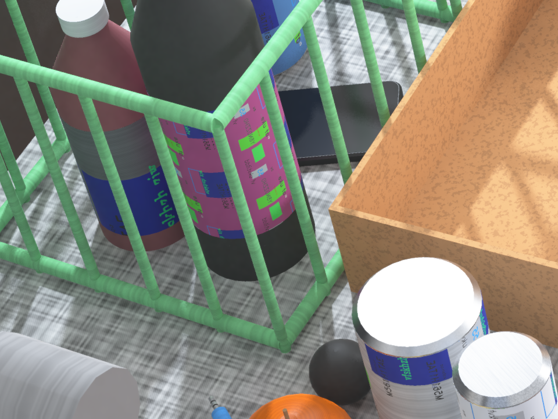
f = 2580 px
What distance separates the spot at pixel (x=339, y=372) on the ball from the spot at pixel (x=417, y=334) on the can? 10 centimeters
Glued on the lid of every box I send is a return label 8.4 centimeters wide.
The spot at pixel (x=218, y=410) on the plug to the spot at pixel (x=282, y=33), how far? 23 centimeters
